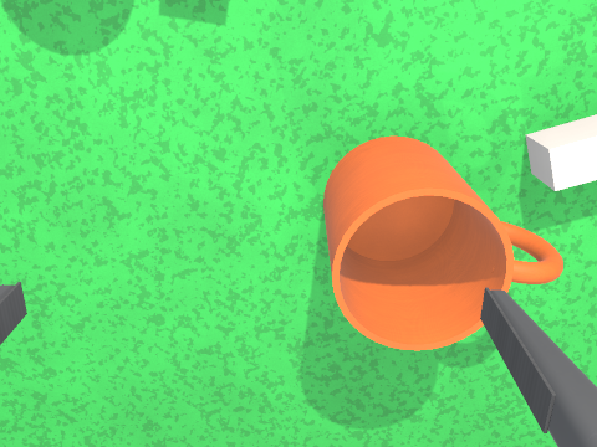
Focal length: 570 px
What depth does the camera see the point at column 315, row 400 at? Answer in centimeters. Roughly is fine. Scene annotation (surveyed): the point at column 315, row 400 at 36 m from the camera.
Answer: 36 m can't be right. It looks like about 36 centimeters.
